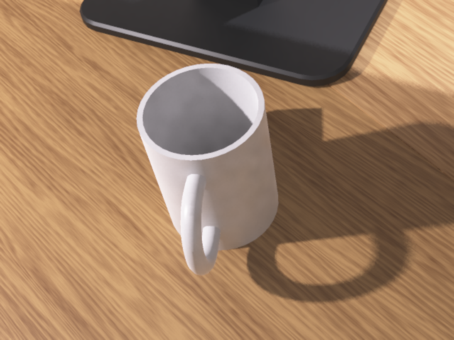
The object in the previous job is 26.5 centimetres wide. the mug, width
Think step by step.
Distance from the camera ≈ 36.6 cm
Edges: (158, 184), (269, 143)
Size in pixels = √((269 − 158)² + (184 − 143)²) = 118 px
Focal length ≈ 700 px
True size = distance from the camera × size in pixels ÷ focal length = 36.6 × 118 ÷ 700 = 6.2 cm
